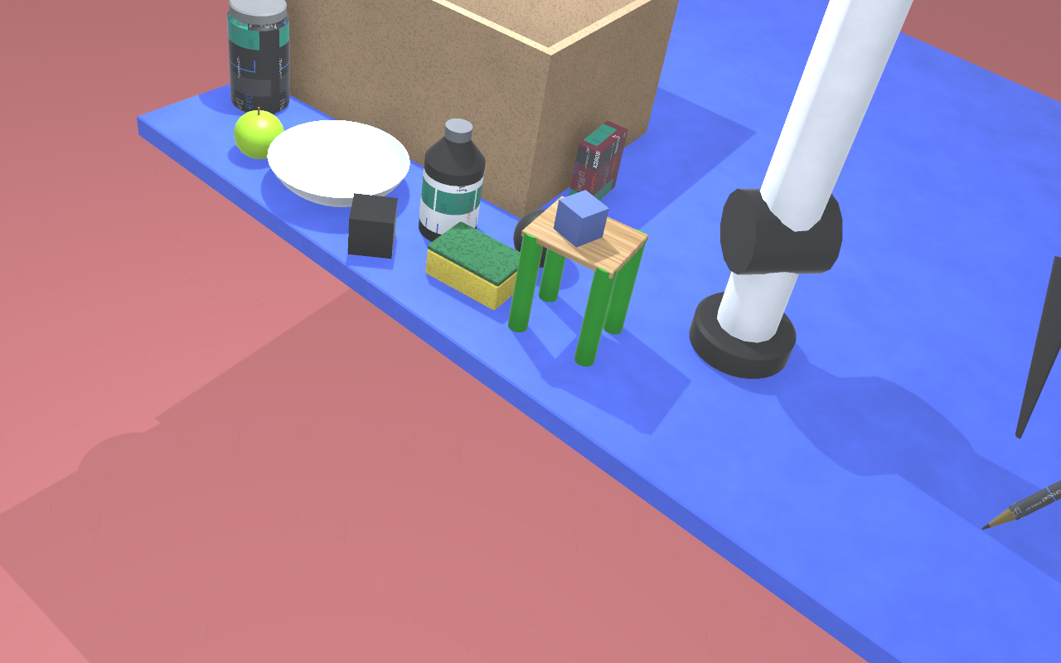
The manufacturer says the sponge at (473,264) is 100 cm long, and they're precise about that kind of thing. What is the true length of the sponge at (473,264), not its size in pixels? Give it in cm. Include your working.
100 cm can't be right, so I'll go by the picture.
Depth: about 117.2 cm
Endpoints: (432, 242), (514, 285)
Apparent size = sqrt((514 - 432)^2 + (285 - 242)^2) = 93 px
Focal length: about 1080 px
Physical size = depth * apparent size / focal length = 117.2 * 93 / 1080 = 10.1 cm
